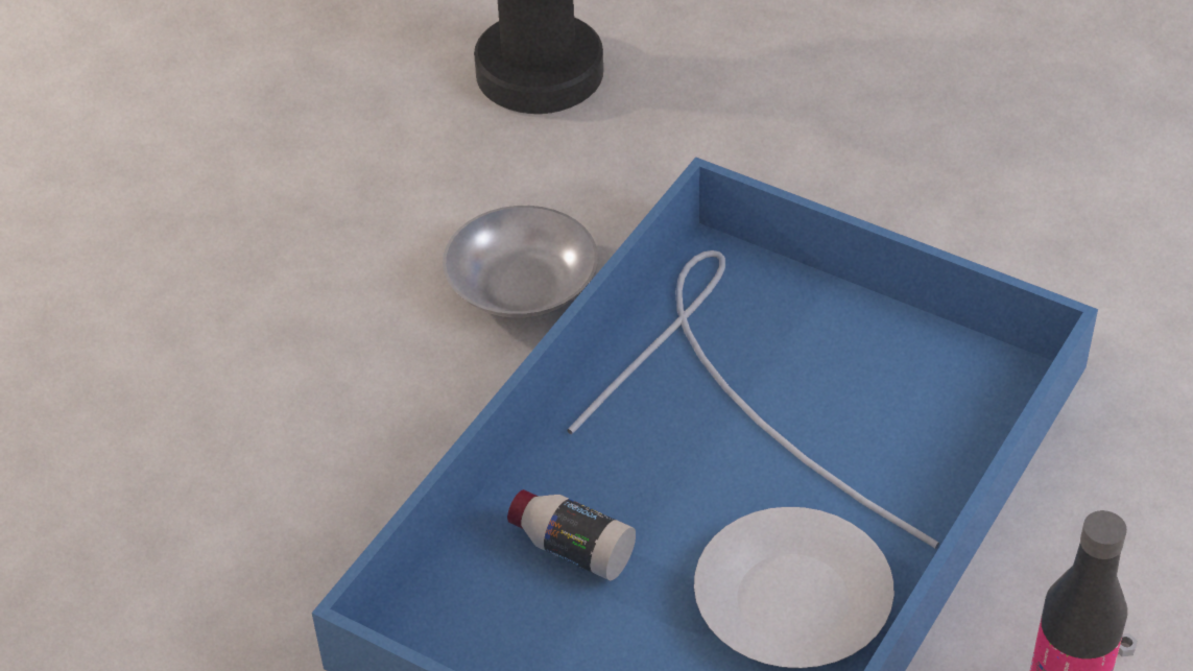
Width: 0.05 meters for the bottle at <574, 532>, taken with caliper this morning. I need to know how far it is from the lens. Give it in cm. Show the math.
True size ~ 5.0 cm (as stated)
Edges: (558, 555), (582, 504)
Apparent size = sqrt((582 - 558)**2 + (555 - 504)**2) = 56 px
Focal length ~ 2130 px
Distance from the camera = focal length * true size / apparent size = 2130 * 5.0 / 56 = 190.2 cm
